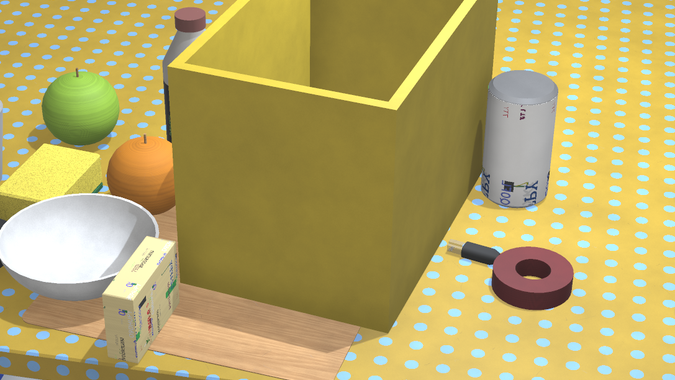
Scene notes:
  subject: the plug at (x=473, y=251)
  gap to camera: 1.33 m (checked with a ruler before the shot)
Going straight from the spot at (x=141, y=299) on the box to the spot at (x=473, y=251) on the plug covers 0.32 m.
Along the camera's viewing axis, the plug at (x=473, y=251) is 1.33 m out.
